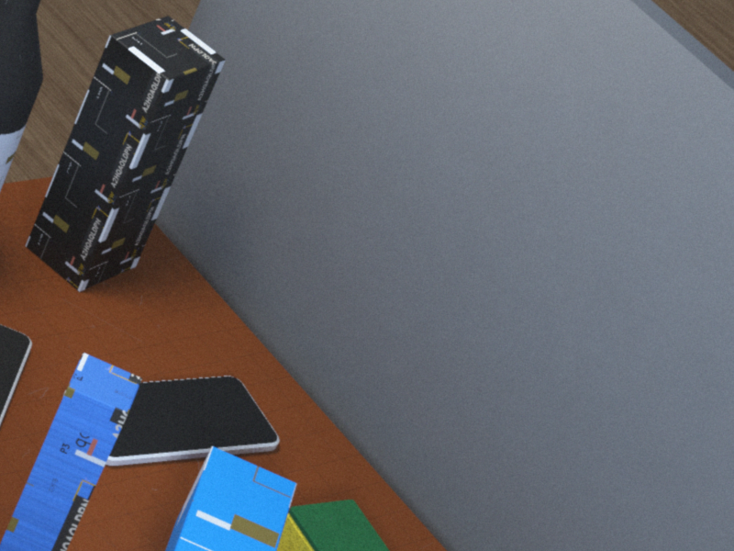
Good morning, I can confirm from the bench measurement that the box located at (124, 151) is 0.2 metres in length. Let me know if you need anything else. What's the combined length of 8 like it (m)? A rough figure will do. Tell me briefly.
It works out to 1.6 metres.

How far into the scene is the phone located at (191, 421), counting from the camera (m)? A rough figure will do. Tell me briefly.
The depth of the phone located at (191, 421) is 1.7 metres.

